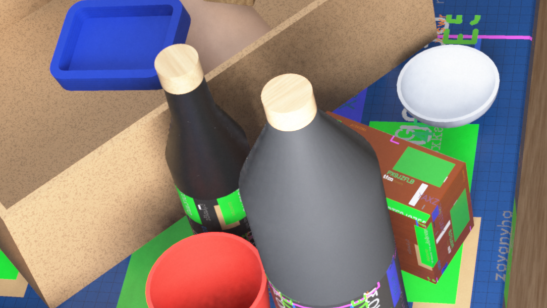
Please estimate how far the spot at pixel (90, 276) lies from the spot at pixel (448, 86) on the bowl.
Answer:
Just about 33.2cm.
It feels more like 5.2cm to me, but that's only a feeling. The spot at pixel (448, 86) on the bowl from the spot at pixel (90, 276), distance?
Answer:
Around 33.2cm, point to point.
